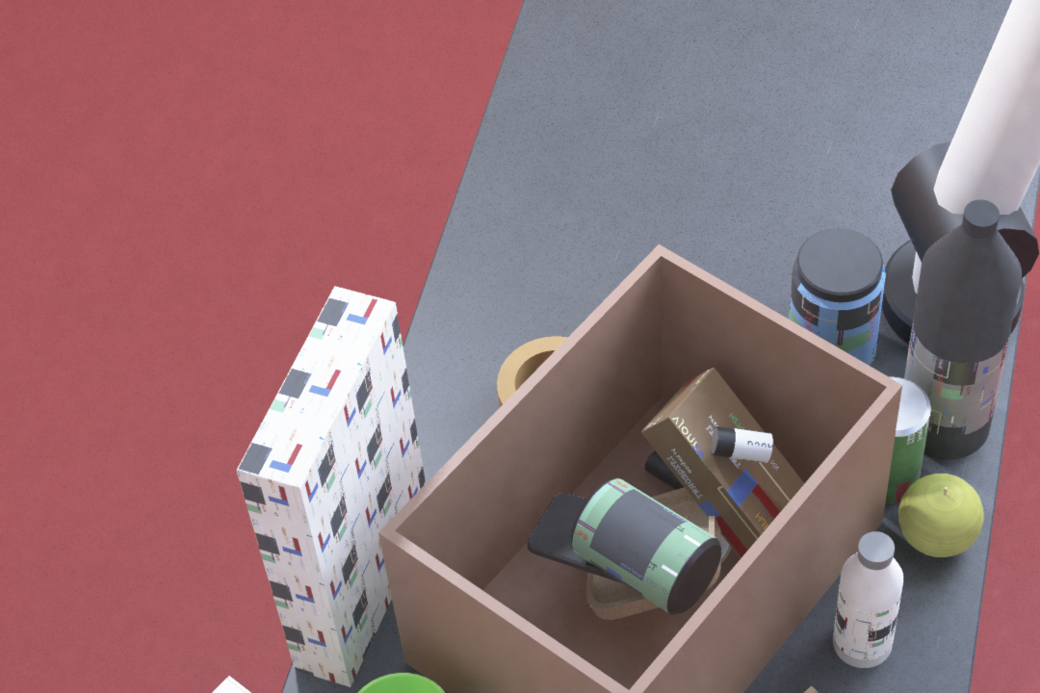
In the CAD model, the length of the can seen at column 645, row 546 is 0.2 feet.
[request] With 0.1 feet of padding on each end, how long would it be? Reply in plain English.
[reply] It works out to 0.4 feet.
